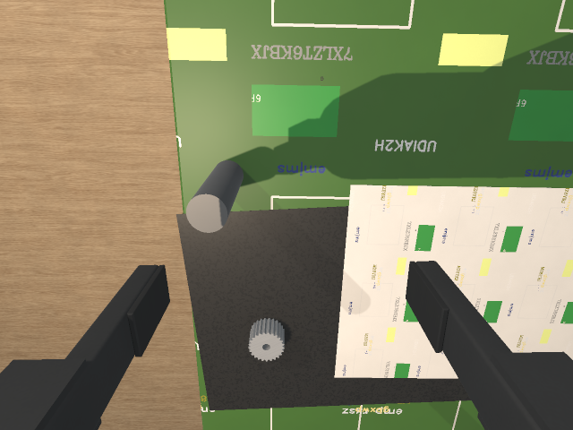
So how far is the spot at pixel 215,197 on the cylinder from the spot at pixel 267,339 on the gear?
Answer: 7 inches
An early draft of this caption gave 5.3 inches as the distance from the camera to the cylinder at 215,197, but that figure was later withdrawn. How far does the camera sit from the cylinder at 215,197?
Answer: 8.4 inches
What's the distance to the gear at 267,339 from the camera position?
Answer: 13.2 inches
